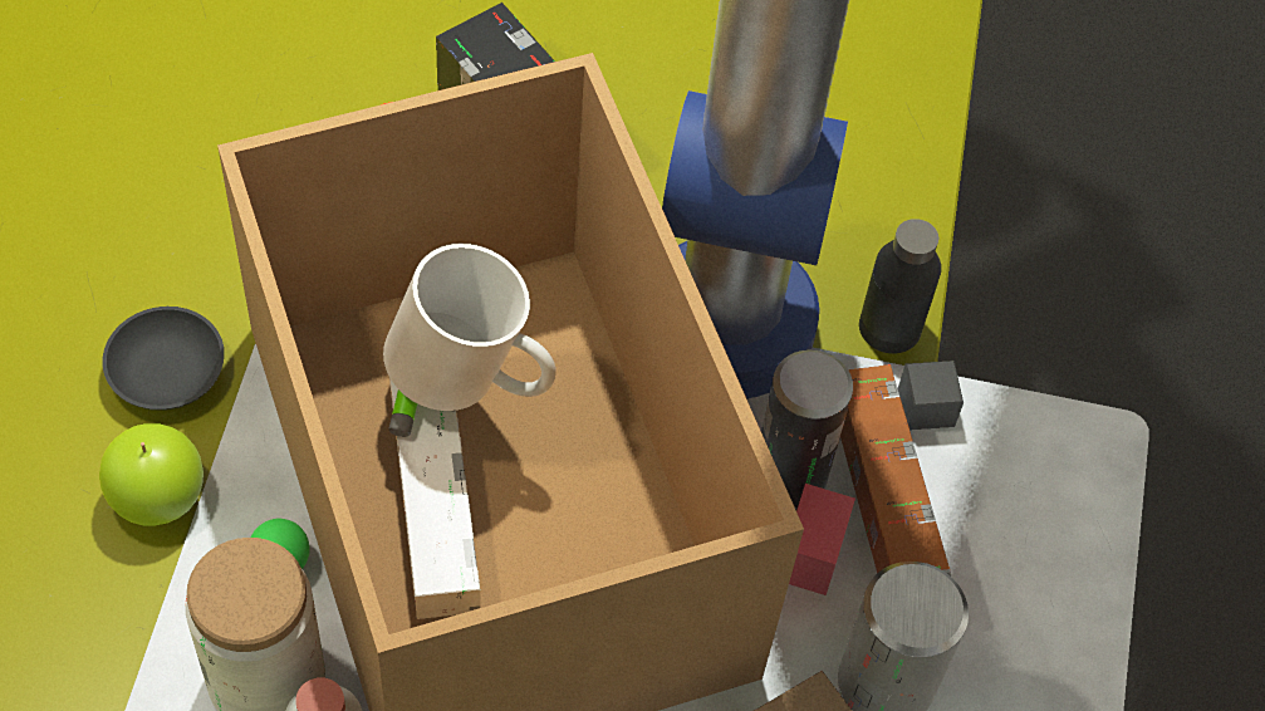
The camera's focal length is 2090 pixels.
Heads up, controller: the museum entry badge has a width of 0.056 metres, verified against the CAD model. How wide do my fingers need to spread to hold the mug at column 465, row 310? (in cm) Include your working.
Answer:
Depth ≈ 141.6 cm
Edges: (385, 339), (526, 314)
Size in the image = √((526 - 385)² + (339 - 314)²) = 143 px
Real size = depth × size in the image / focal length = 141.6 × 143 / 2090 = 9.7 cm
